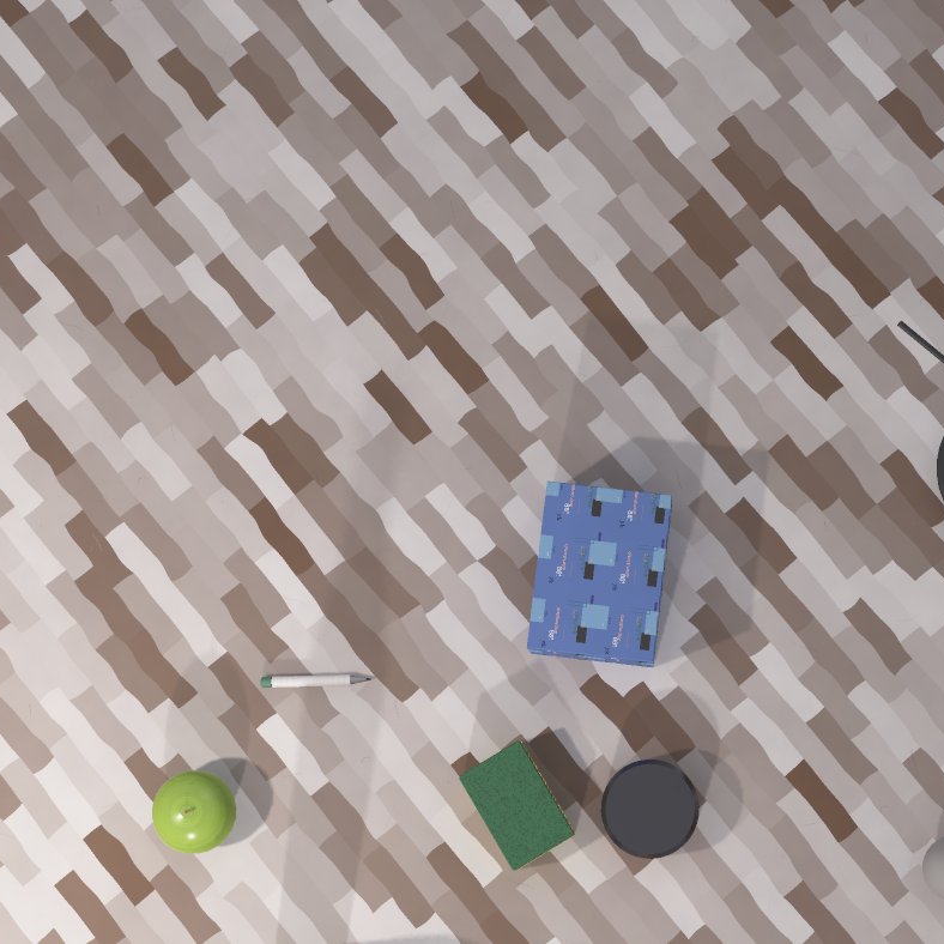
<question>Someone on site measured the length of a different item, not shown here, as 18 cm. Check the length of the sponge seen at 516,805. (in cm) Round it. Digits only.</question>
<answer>9</answer>
